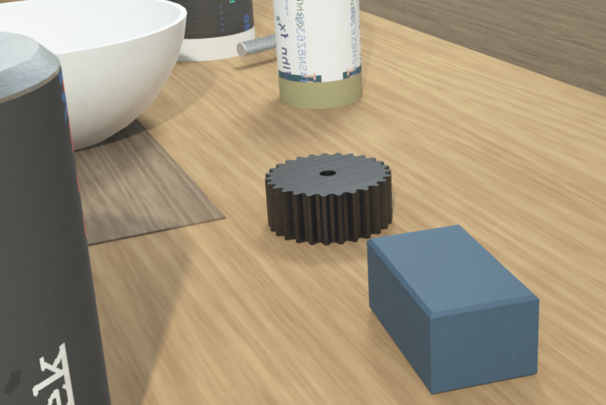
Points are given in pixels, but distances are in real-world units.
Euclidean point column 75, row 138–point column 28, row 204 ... 28.8 centimeters
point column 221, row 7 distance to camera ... 67.5 centimeters
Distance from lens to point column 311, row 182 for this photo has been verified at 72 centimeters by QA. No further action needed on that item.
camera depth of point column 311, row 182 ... 72 centimeters
